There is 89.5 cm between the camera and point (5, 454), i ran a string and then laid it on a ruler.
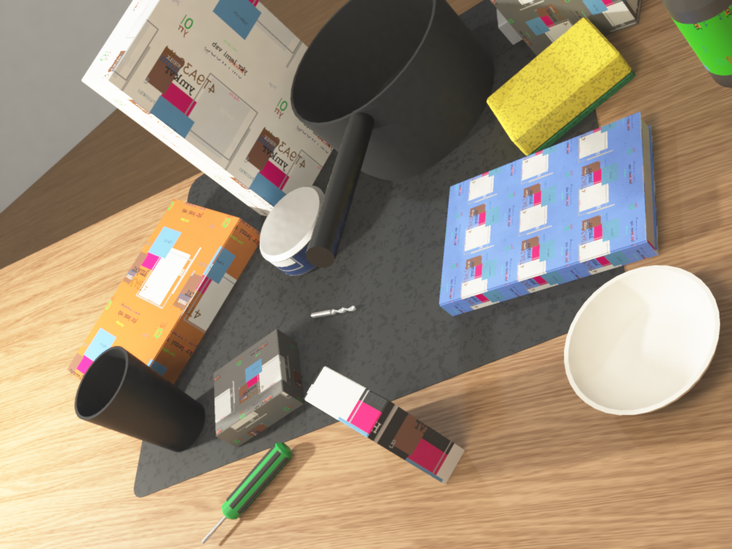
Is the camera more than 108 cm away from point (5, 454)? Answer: Nope.
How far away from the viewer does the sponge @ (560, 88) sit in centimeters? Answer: 60.3
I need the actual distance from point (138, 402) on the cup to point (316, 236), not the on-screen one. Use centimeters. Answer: 20.1
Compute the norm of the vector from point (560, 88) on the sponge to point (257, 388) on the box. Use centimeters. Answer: 28.3
